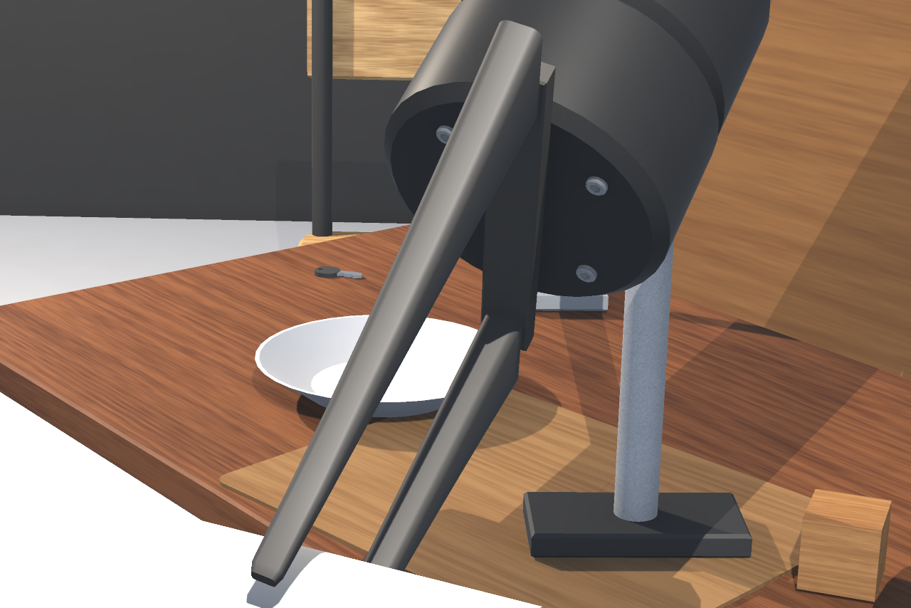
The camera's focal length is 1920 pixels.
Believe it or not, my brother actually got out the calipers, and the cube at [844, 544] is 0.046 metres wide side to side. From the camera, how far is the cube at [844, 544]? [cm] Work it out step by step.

Actual size = 4.6 cm (your figure)
Opposite edges: (801, 538), (886, 551)
Apparent size = √((886 - 801)² + (551 - 538)²) = 86 px
Distance = focal length × actual size / apparent size = 1920 × 4.6 / 86 = 102.7 cm
